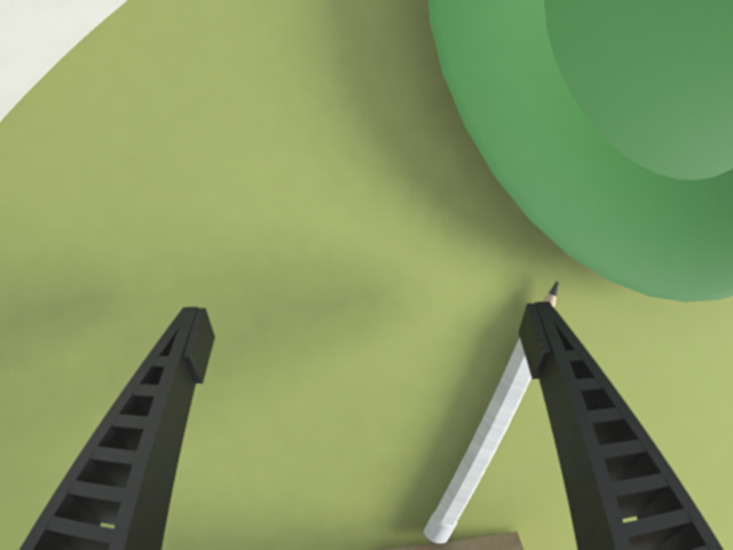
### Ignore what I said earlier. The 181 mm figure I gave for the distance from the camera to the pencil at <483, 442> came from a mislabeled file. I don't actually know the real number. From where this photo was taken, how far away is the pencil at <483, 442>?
approx. 154 mm

